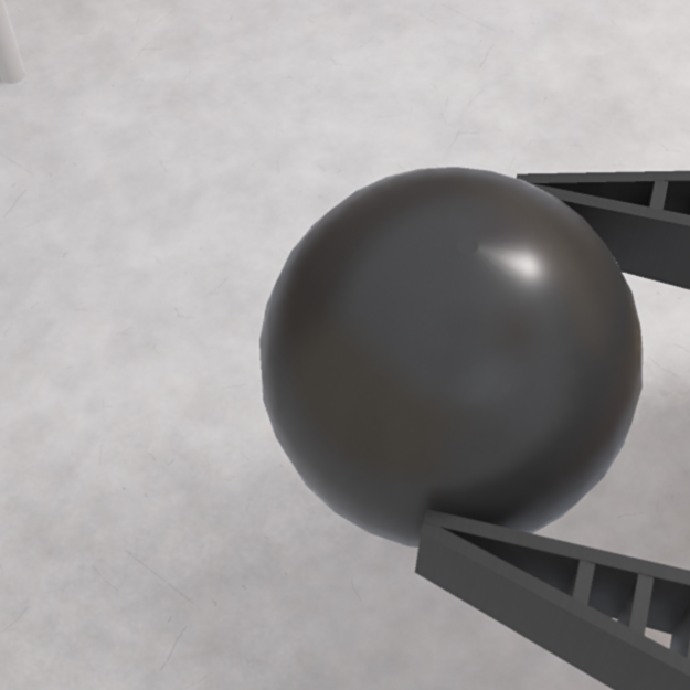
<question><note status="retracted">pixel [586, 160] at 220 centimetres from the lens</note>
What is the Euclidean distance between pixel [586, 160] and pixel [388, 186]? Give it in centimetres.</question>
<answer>approx. 138.3 centimeters</answer>
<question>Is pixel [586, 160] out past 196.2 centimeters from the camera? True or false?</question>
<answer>false</answer>
